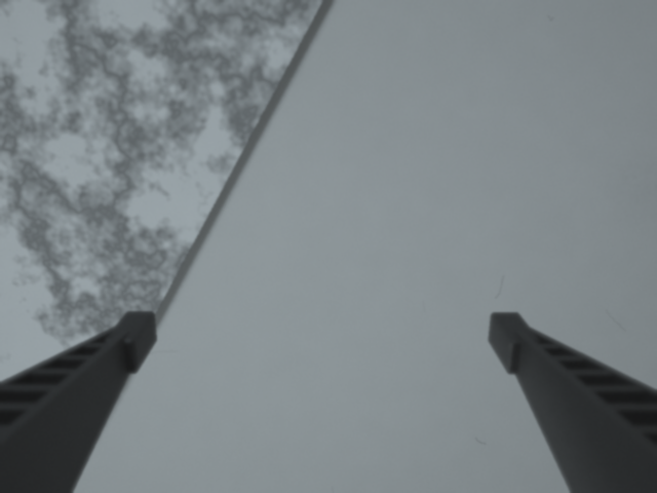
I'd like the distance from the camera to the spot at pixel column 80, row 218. 180 millimetres.
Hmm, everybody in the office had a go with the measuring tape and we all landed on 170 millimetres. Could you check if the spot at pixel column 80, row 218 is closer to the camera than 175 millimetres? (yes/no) Yes.
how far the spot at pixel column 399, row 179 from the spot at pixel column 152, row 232 76 millimetres.
